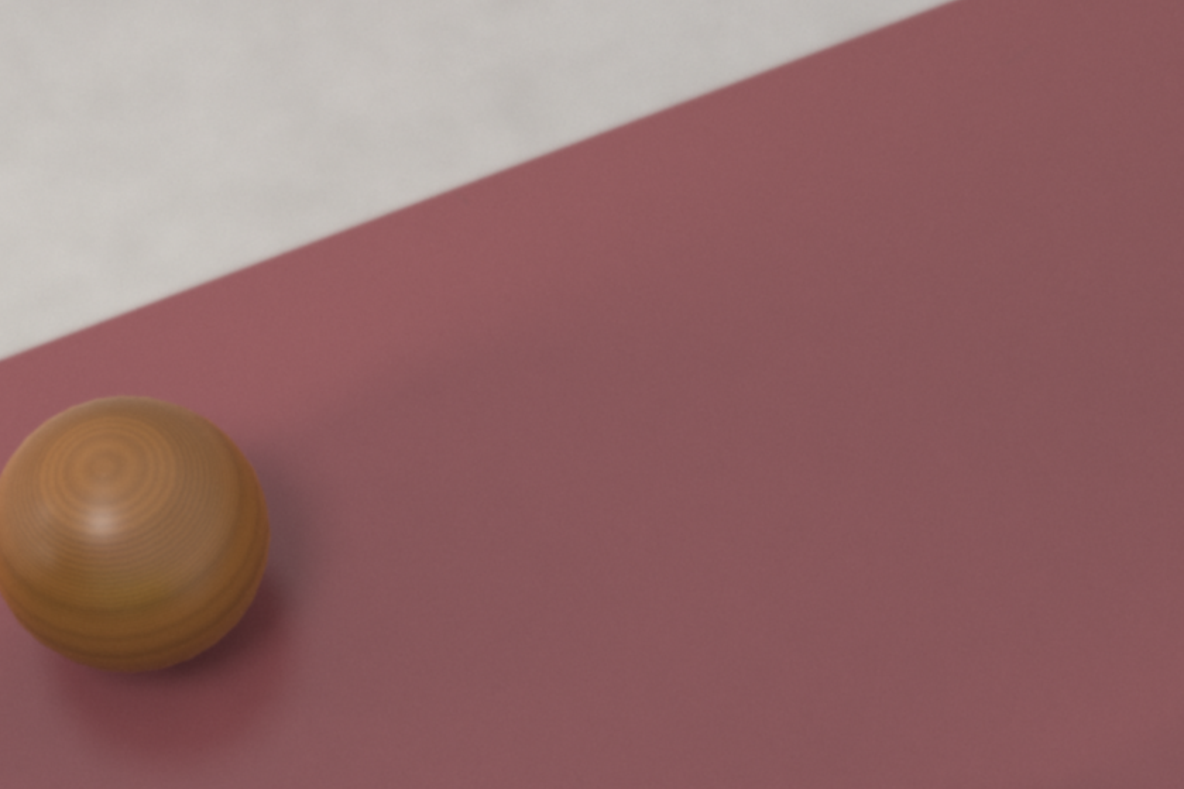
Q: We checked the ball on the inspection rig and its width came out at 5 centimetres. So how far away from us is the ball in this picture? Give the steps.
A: Real size ≈ 5.0 cm (your figure)
Opposite edges: (3, 471), (253, 596)
Apparent size = √((253 − 3)² + (596 − 471)²) = 280 px
Focal length ≈ 1780 px
Depth = focal length × real size / apparent size = 1780 × 5.0 / 280 = 31.8 cm
